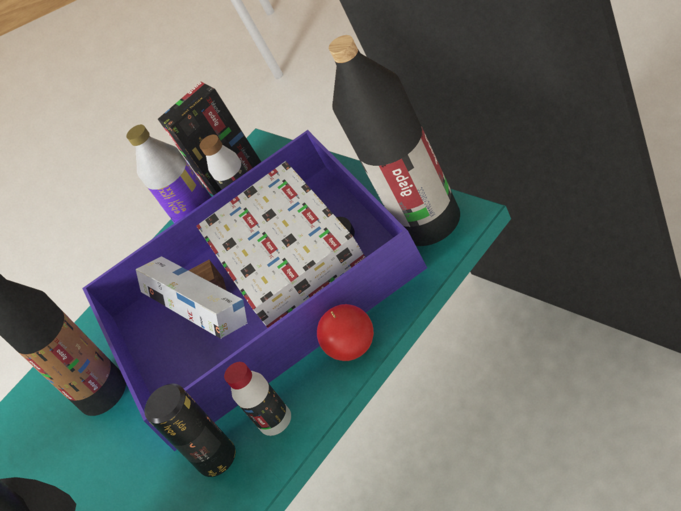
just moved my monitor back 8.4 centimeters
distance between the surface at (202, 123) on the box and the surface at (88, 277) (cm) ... 143.3
